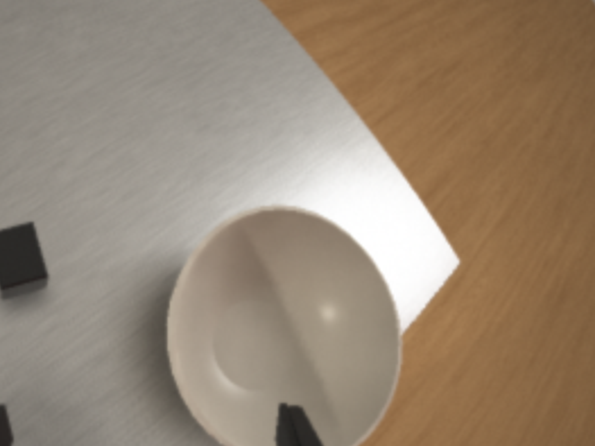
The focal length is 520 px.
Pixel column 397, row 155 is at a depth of 157.7 cm.
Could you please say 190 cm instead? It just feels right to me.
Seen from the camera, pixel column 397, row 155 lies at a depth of 157.7 cm.
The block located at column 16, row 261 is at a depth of 25.7 cm.
